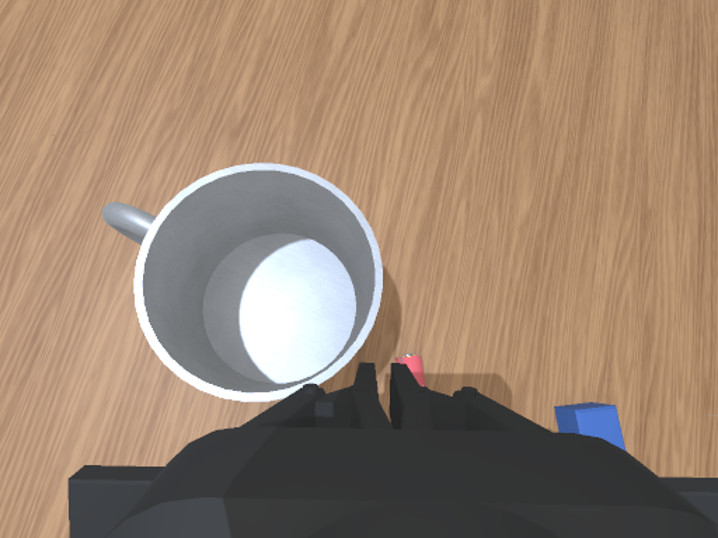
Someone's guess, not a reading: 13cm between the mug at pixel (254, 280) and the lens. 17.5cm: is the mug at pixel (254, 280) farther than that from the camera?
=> Yes.
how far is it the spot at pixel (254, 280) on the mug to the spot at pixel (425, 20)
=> Around 22cm.
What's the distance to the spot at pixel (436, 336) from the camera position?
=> Close to 23.9cm.
